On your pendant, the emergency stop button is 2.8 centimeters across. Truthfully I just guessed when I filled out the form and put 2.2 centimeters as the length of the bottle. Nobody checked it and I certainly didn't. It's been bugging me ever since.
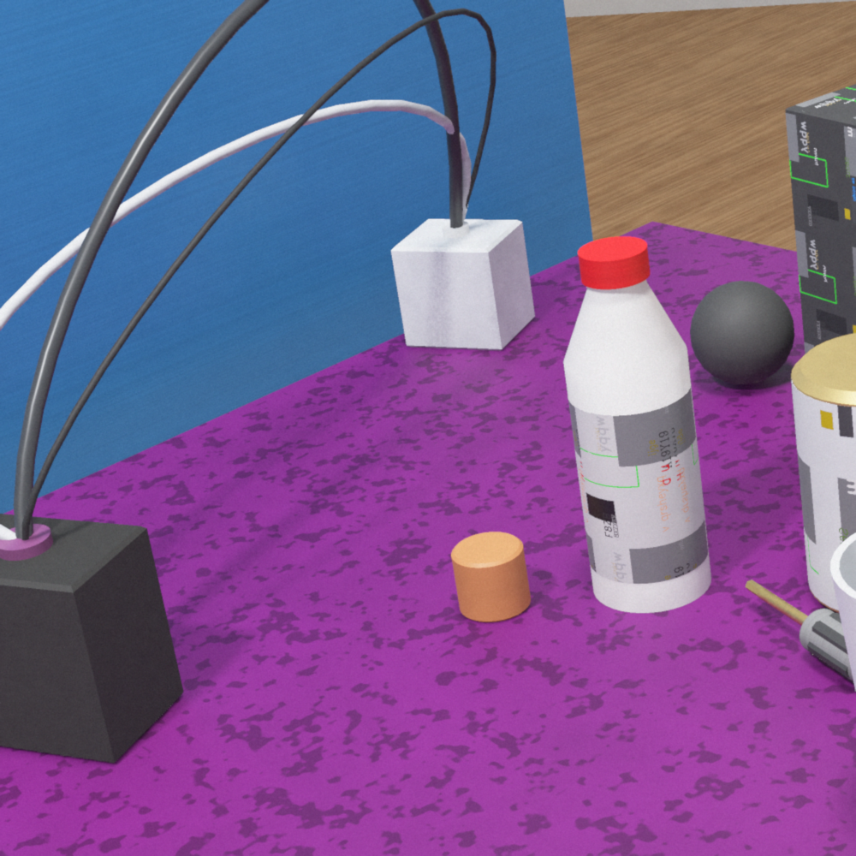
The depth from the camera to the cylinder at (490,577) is 96.4 centimeters.
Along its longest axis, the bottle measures 17 centimeters.
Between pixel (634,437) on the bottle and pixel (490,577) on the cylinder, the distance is 9.6 centimeters.
